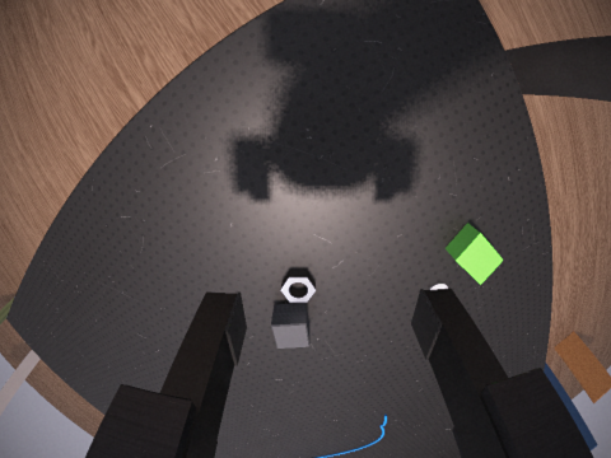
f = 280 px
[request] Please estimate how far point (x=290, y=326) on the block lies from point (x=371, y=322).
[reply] around 8.8 centimeters
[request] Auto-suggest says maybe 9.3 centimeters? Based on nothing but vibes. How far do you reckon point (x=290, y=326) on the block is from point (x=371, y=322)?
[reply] around 8.8 centimeters
